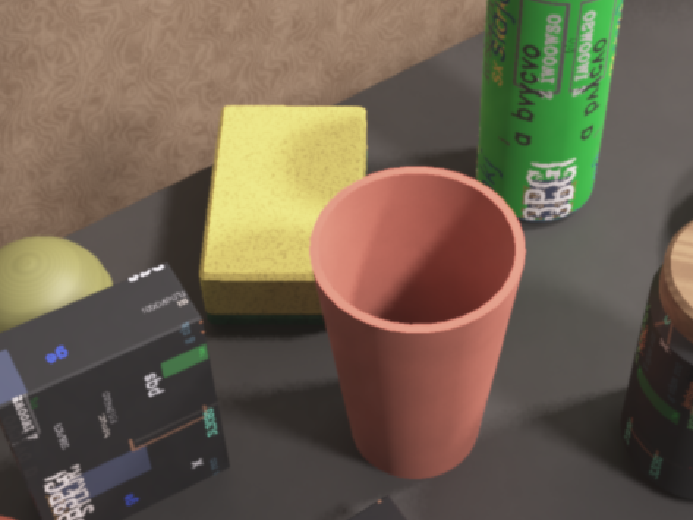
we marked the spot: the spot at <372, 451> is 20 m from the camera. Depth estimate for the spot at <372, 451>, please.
20 m can't be right. It looks like about 20 inches.
